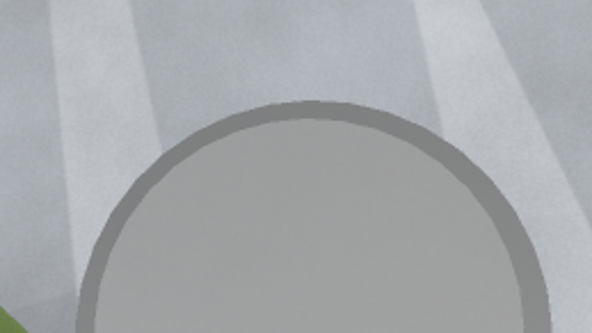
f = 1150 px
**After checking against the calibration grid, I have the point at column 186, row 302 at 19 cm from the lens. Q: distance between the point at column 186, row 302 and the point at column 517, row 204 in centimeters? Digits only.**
17

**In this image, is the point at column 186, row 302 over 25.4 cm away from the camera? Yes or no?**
no

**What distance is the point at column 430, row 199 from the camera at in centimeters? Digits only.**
19

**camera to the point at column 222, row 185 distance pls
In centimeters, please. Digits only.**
19.4

